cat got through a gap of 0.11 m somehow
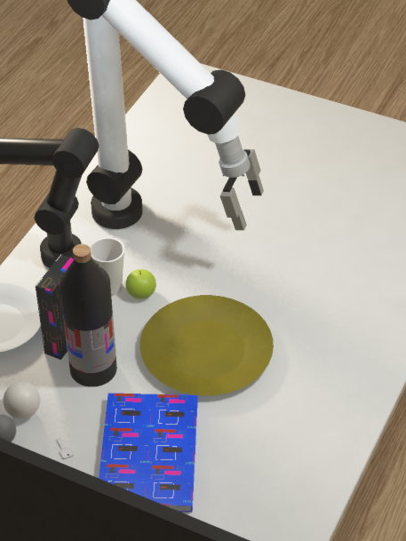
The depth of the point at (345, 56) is 4.55 m.
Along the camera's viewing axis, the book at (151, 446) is 2.22 m out.
